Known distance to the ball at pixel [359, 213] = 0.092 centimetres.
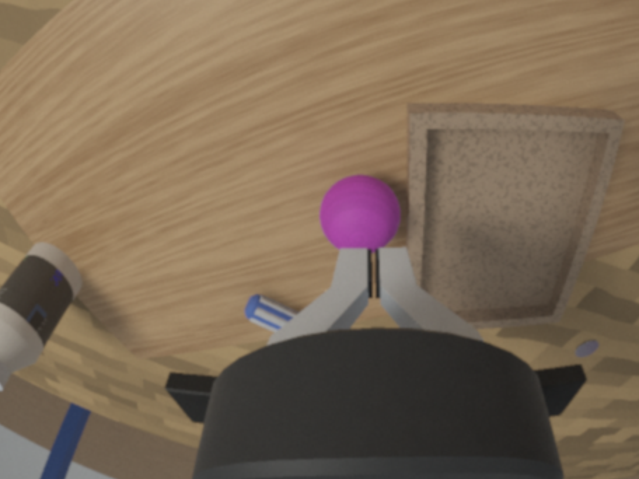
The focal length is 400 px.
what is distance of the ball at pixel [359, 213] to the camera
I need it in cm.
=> About 17.7 centimetres, going by the photo. Is 0.092 centimetres a typo?
